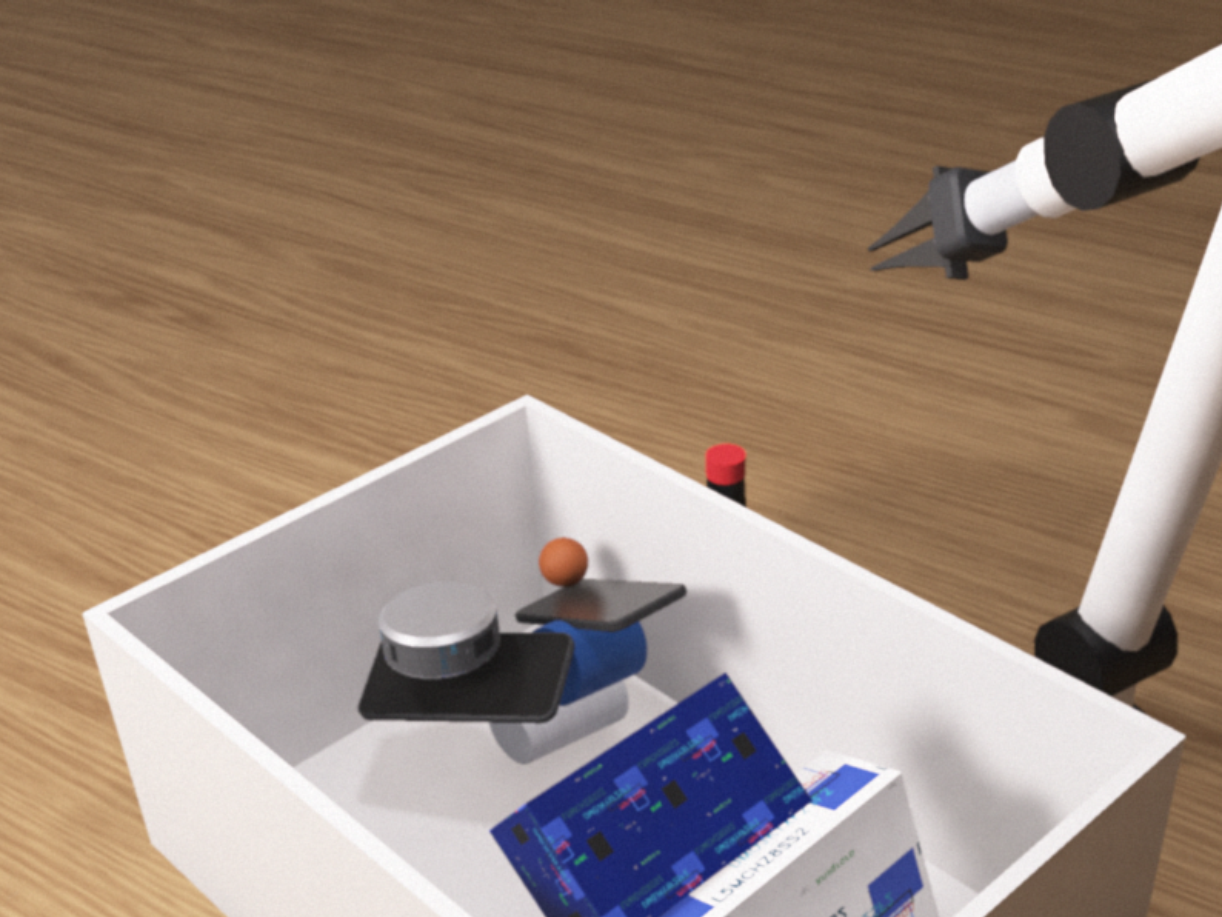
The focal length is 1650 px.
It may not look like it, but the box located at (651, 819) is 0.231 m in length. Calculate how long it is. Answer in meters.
0.231 meters

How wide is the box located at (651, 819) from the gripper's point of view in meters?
approx. 0.126 meters

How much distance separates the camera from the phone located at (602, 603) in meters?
approx. 1.636 meters

